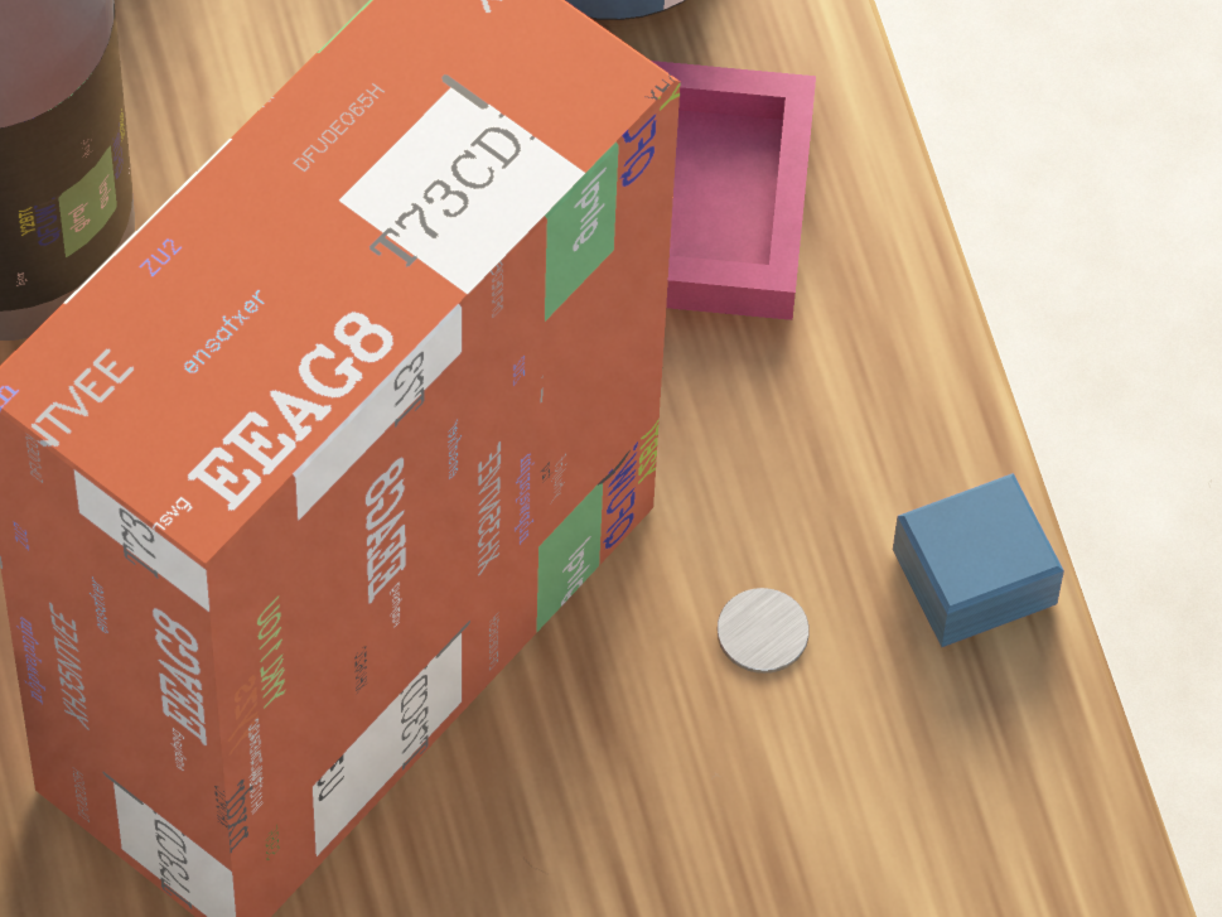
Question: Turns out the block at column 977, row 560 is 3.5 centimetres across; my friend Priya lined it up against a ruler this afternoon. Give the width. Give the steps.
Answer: True span ≈ 3.5 cm, as given
Answer: 3.5 cm
